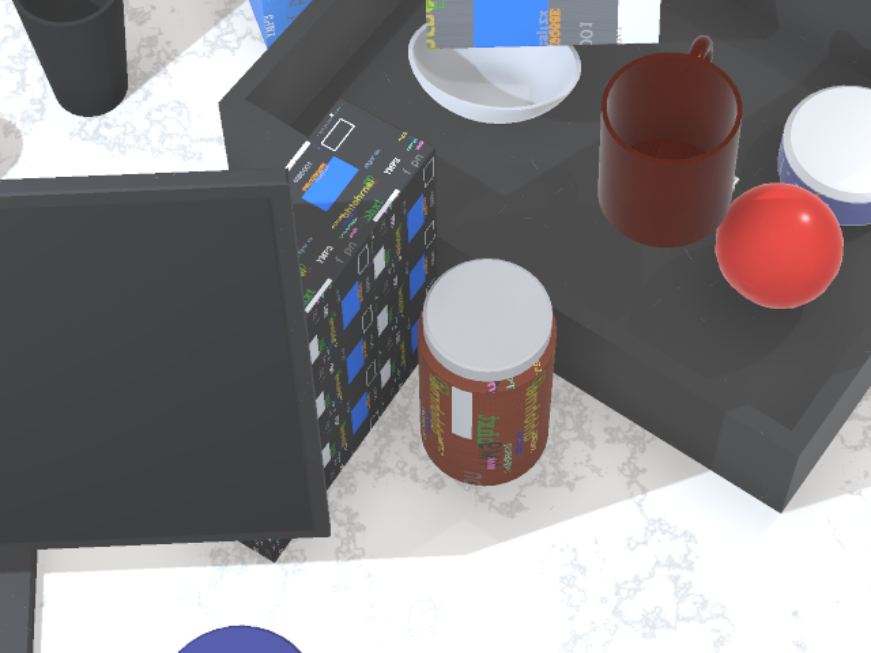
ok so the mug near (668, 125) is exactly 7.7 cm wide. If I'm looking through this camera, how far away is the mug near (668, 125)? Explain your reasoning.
Real size ~ 7.7 cm, as given
Edge pixels: (600, 137), (738, 144)
Size in the image = sqrt((738 - 600)**2 + (144 - 137)**2) = 138 px
Focal length ~ 2250 px
Distance = focal length * real size / size in the image = 2250 * 7.7 / 138 = 125.5 cm
